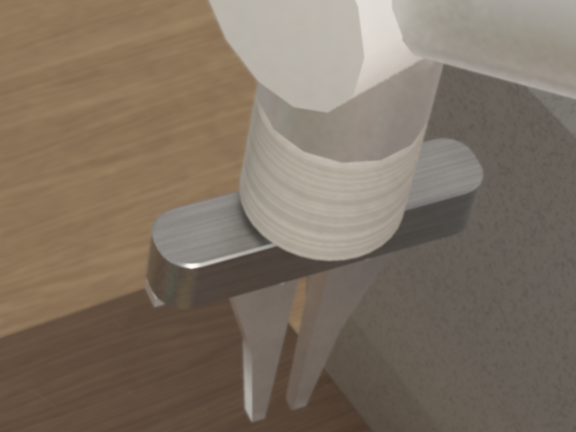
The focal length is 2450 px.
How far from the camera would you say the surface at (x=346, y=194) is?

Roughly 31.8 inches.

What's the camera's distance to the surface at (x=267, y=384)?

Roughly 36.7 inches.

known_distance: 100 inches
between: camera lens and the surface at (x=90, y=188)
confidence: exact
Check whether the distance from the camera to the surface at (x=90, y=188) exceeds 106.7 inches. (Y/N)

N.

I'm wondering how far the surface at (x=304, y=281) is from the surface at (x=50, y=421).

Roughly 50 inches.

